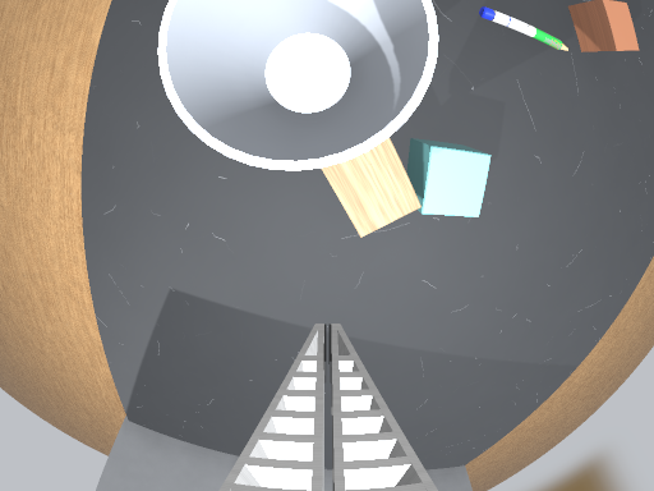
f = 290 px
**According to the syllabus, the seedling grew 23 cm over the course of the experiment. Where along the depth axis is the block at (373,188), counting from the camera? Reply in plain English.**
The depth of the block at (373,188) is 14.9 cm.

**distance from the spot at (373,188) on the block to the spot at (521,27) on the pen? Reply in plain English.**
From the spot at (373,188) on the block to the spot at (521,27) on the pen it is 16.6 cm.

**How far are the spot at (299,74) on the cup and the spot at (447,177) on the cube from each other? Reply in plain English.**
The distance from the spot at (299,74) on the cup to the spot at (447,177) on the cube is 10.6 cm.

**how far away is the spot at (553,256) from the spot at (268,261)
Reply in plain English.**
Measured point to point, the spot at (268,261) and the spot at (553,256) are 26.3 cm apart.

